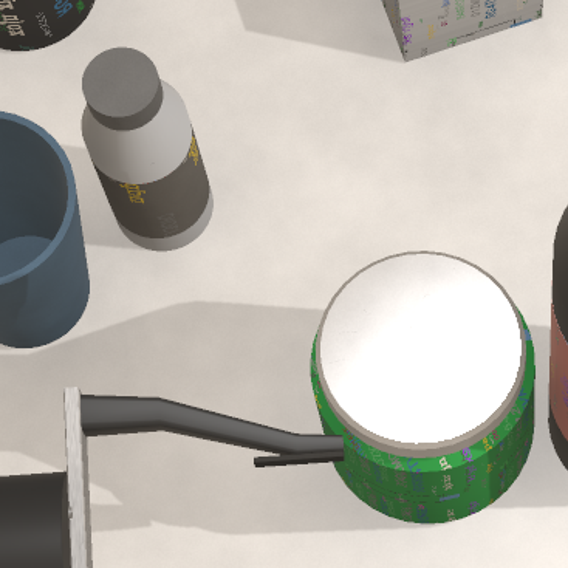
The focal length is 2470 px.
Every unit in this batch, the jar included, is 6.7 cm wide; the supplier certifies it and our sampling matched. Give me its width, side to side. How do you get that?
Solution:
Real span ≈ 6.7 cm (from the question)
No estimate is needed, so the answer is 6.7 cm.
